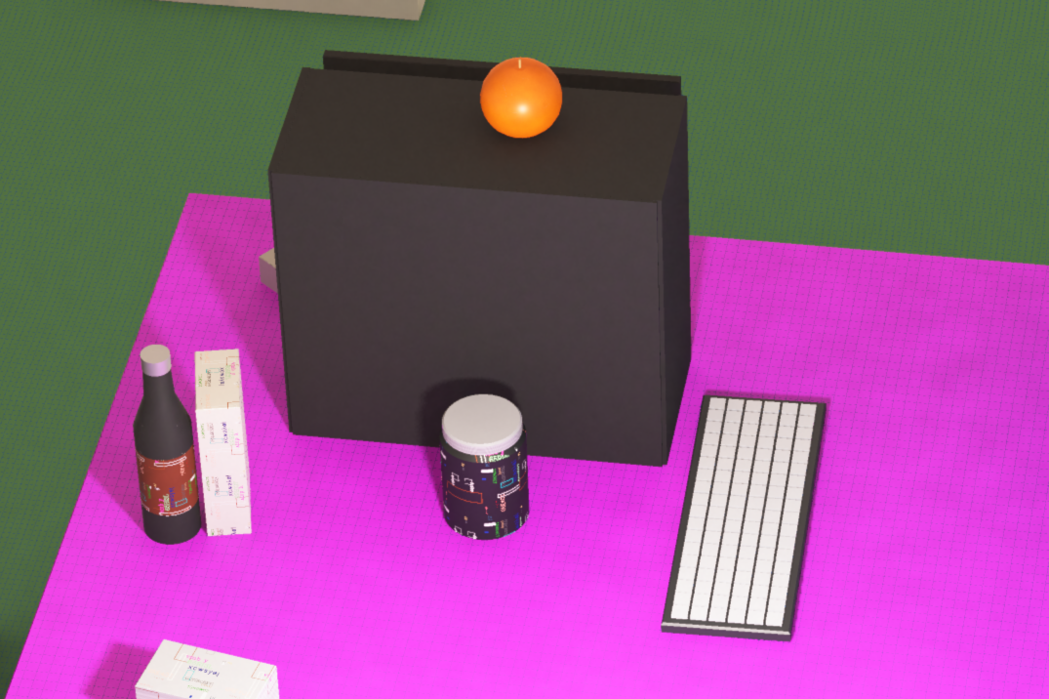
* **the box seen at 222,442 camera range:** 532 centimeters.
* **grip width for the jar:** 9 centimeters.
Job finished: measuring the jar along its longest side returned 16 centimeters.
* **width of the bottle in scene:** 6 centimeters.
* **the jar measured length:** 16 centimeters.
